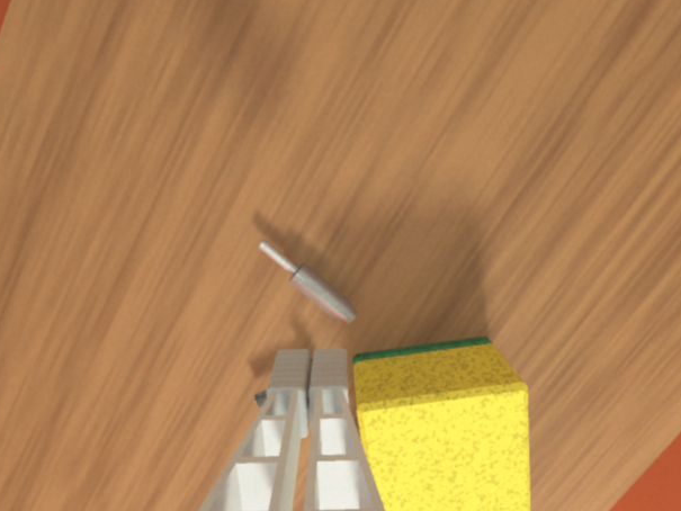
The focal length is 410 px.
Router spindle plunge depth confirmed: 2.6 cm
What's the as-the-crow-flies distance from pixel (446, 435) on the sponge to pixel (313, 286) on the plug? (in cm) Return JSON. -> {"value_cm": 7.1}
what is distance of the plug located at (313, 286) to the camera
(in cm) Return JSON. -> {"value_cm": 15.9}
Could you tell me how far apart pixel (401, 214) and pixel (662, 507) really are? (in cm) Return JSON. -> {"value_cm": 19.9}
